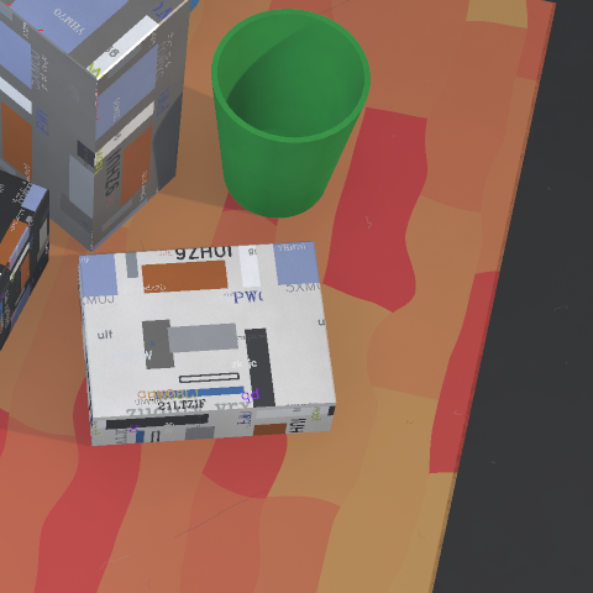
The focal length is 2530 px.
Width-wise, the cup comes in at 0.07 m.
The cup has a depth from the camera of 1.27 m.
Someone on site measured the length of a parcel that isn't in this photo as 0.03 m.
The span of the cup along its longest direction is 0.1 m.
